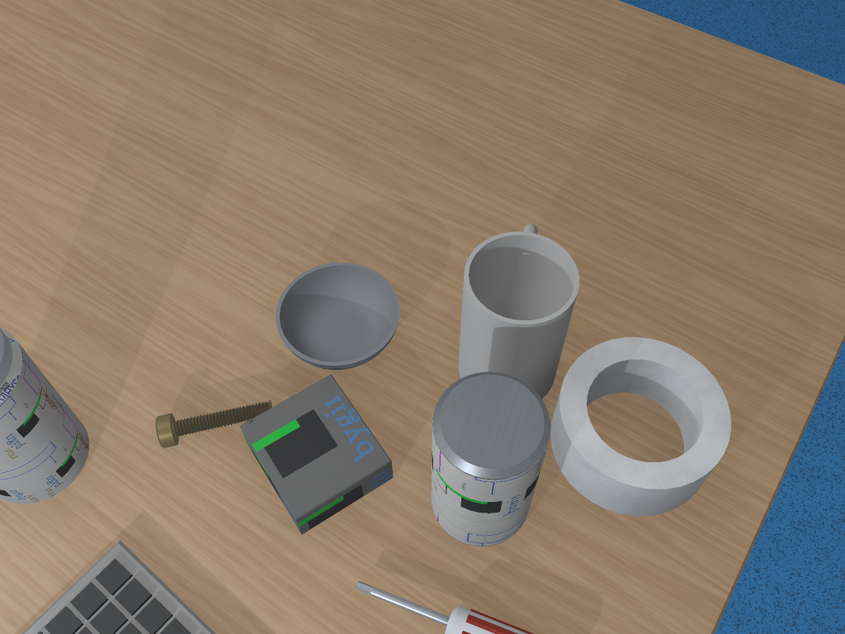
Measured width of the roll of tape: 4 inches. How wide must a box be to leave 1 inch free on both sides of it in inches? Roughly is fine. 6 inches
